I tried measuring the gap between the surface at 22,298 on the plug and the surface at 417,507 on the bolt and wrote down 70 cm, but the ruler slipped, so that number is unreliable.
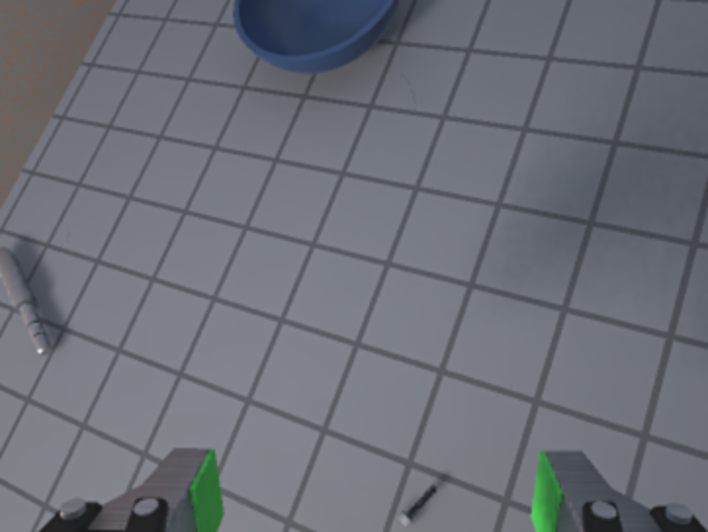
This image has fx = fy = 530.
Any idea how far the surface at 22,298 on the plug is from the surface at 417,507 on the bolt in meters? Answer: 0.215 metres
